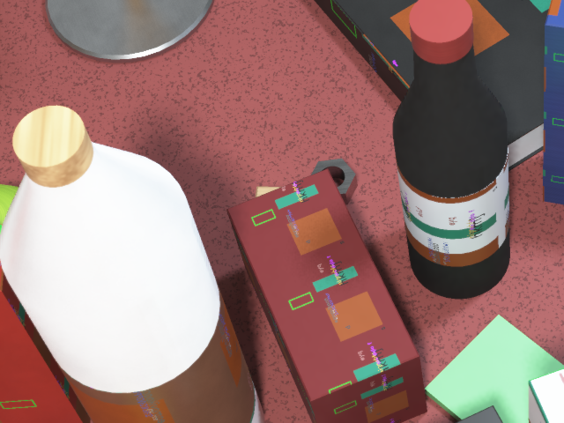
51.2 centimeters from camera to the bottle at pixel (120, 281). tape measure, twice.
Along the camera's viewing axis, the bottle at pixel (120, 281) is 51.2 centimeters out.
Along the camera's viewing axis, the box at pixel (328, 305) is 64.4 centimeters out.
